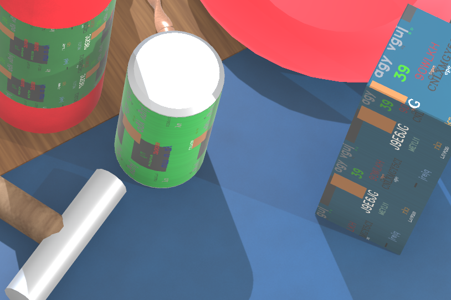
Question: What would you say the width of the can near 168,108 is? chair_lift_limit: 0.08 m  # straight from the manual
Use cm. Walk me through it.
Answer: Distance from the camera ≈ 135.5 cm
Edges: (122, 98), (213, 120)
Size in the image = √((213 − 122)² + (120 − 98)²) = 94 px
Focal length ≈ 1980 px
True size = distance from the camera × size in the image ÷ focal length = 135.5 × 94 ÷ 1980 = 6.4 cm
